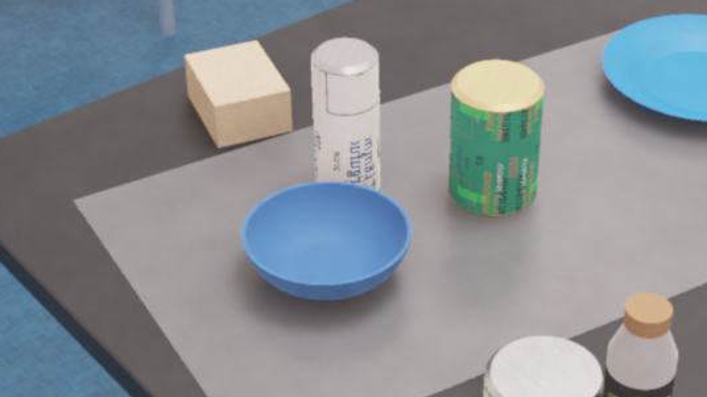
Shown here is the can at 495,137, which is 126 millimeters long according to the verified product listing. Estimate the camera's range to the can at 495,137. 1171 millimeters
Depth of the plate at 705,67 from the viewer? 1403 millimeters
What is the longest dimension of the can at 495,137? 126 millimeters
